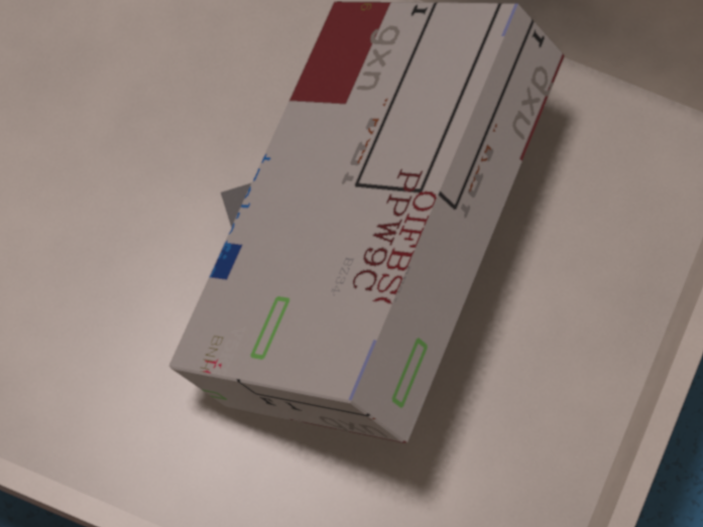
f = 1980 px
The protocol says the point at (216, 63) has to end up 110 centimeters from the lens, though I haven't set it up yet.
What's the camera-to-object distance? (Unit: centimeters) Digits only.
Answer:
82.1
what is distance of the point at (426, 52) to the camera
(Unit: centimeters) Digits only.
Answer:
74.1
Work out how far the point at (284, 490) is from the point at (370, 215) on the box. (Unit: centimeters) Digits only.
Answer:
13
